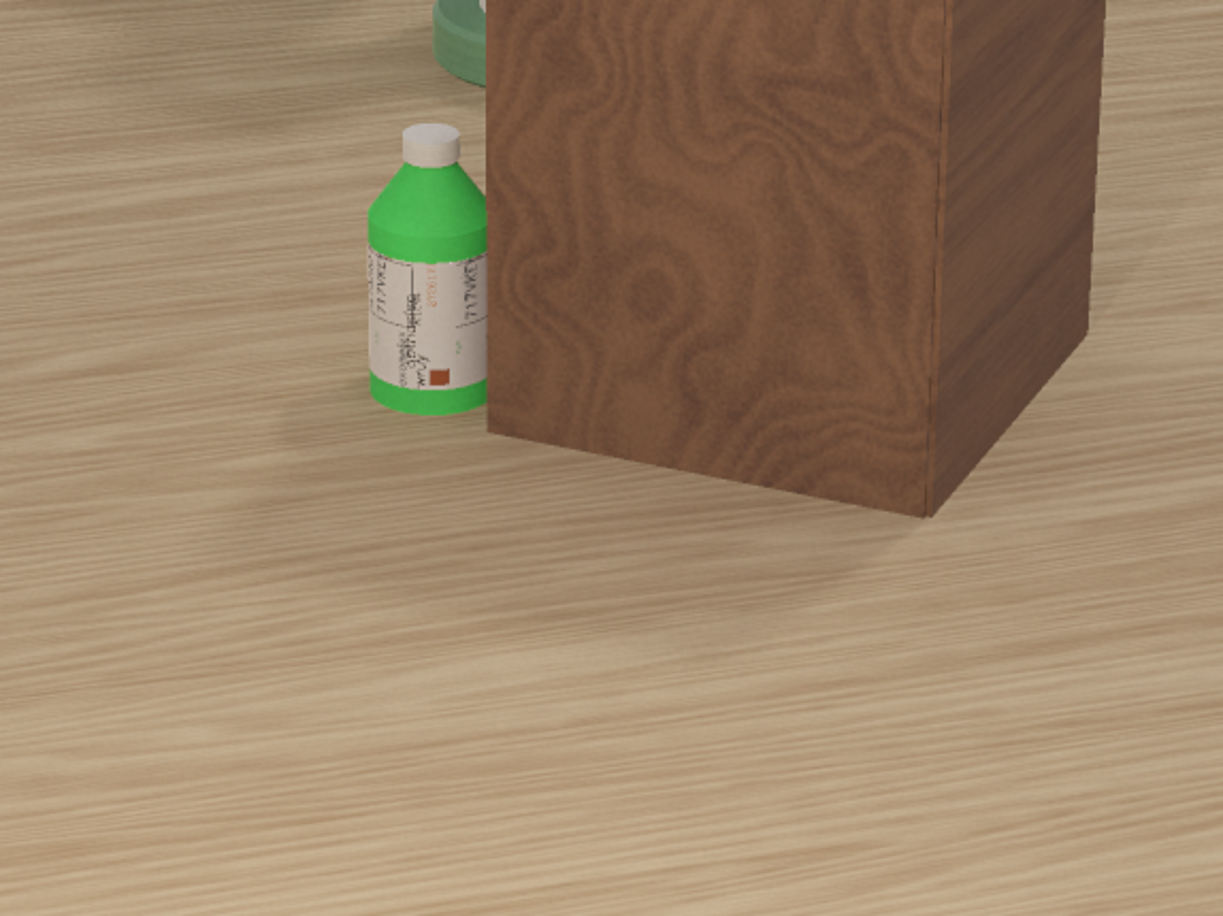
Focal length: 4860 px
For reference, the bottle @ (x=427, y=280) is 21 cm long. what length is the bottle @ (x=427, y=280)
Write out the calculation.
Actual size ≈ 21.0 cm (given)
So the length is 21.0 cm.
